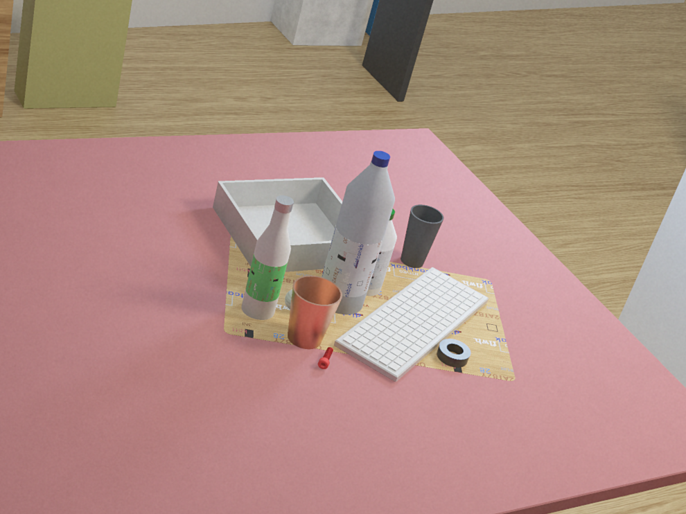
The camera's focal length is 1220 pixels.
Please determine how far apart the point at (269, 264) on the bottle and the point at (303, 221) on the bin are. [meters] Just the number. 0.38
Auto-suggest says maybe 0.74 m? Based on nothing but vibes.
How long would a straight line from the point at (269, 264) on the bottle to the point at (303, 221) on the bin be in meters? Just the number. 0.38
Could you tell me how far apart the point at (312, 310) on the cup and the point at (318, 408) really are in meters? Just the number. 0.17
